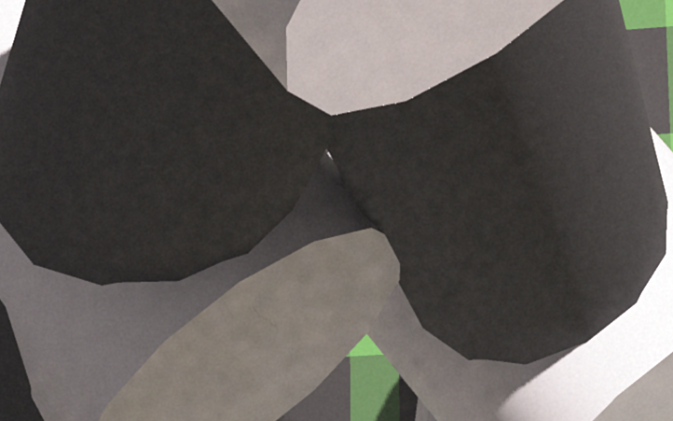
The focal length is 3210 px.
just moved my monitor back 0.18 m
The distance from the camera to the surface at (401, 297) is 0.7 m.
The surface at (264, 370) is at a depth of 0.64 m.
